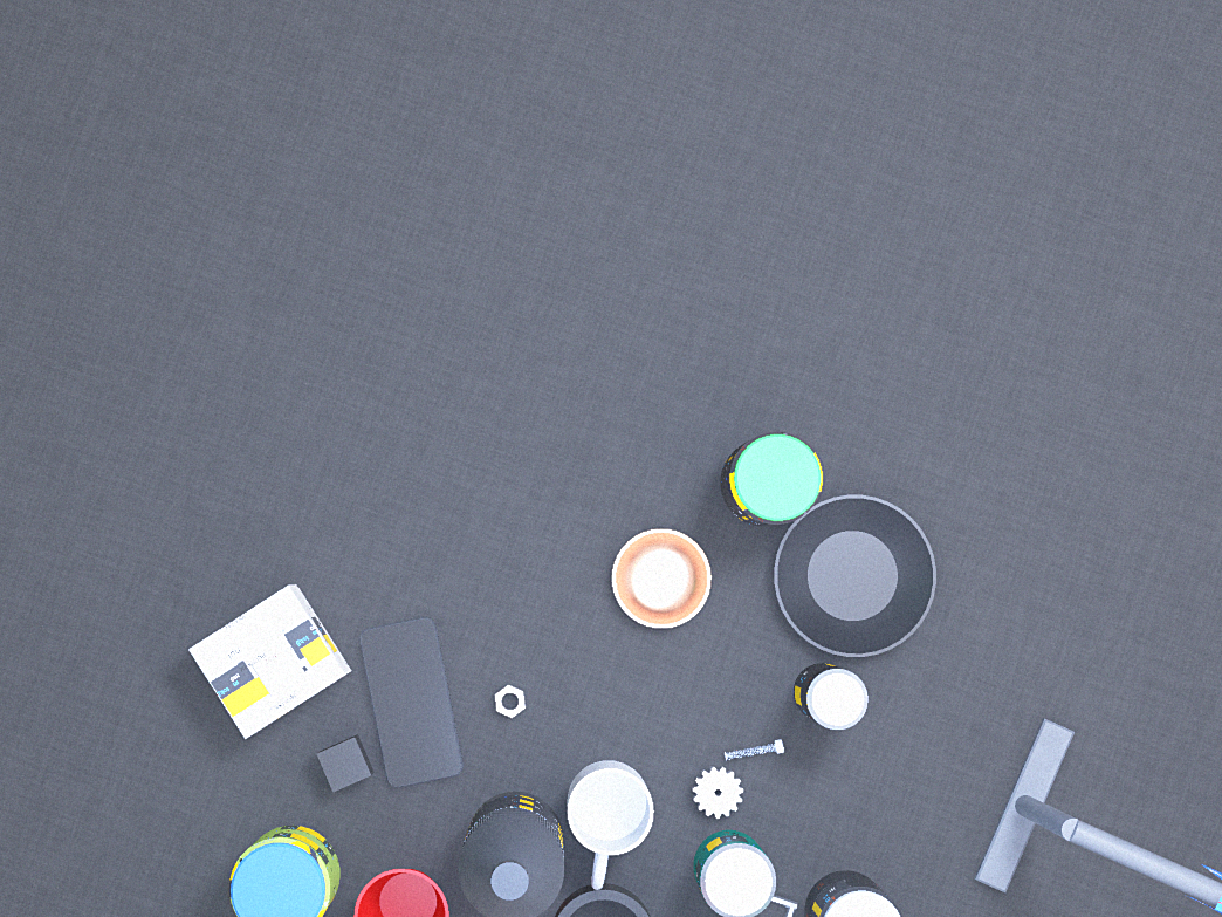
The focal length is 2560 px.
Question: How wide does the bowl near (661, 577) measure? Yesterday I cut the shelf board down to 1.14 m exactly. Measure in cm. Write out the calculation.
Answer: Distance ≈ 235.5 cm
Opposite edges: (612, 578), (709, 578)
Apparent size = 709 - 612 = 97 px
True size = distance * apparent size / focal length = 235.5 * 97 / 2560 = 8.9 cm
